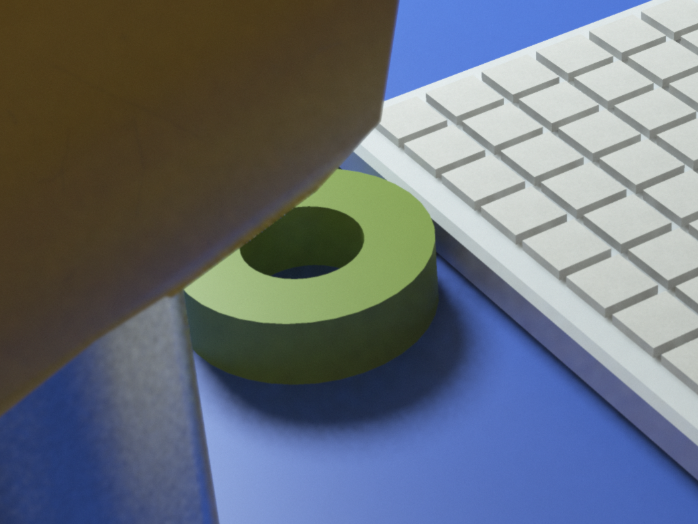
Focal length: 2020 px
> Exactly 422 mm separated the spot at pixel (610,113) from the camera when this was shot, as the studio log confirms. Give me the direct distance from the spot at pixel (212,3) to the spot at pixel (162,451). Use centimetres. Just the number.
5.2
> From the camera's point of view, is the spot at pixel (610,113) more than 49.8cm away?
No
